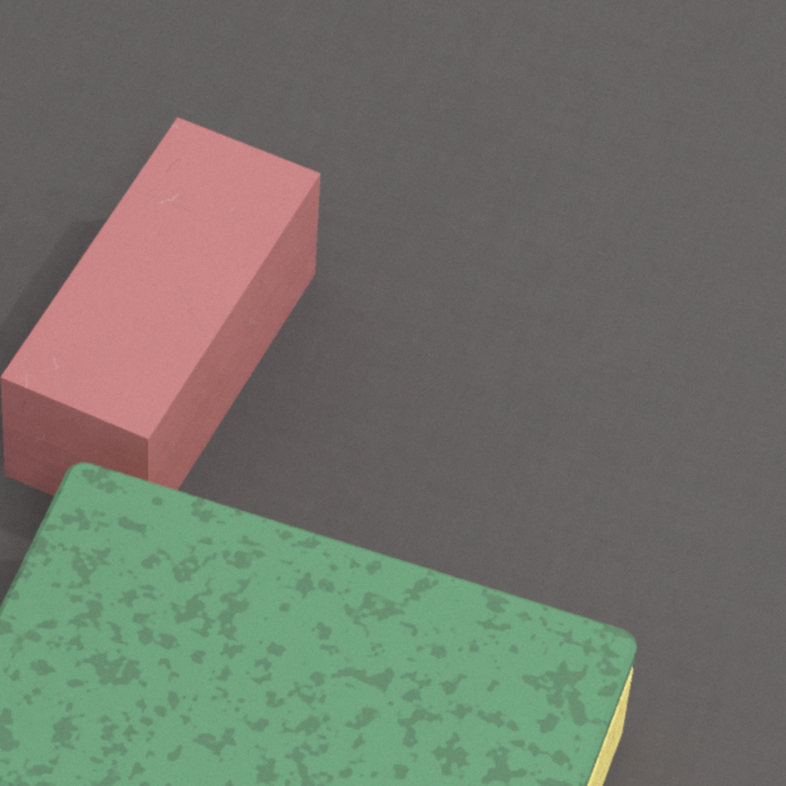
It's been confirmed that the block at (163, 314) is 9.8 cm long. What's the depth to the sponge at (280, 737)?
91.7 cm.
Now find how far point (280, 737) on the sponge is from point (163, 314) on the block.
I get 11.9 cm.
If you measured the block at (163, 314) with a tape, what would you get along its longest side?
It's 9.8 cm long.
